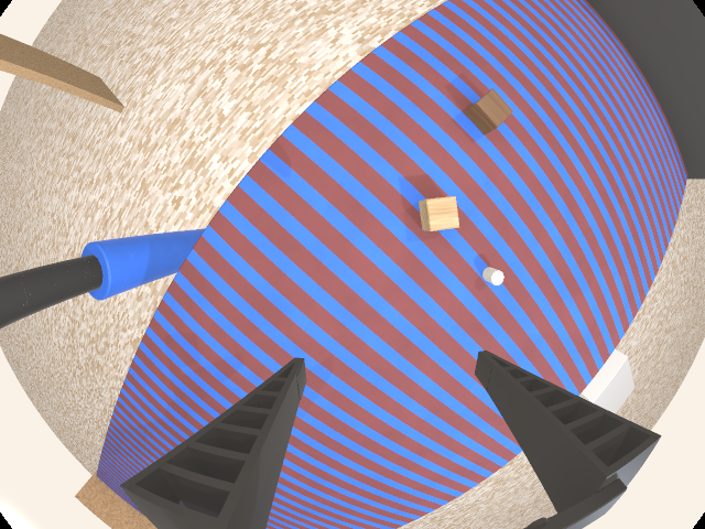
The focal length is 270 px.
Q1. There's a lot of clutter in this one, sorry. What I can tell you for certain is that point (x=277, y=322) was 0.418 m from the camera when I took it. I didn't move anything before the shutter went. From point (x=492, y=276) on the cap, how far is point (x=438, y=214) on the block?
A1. 0.134 m

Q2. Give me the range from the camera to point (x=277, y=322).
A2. 0.418 m

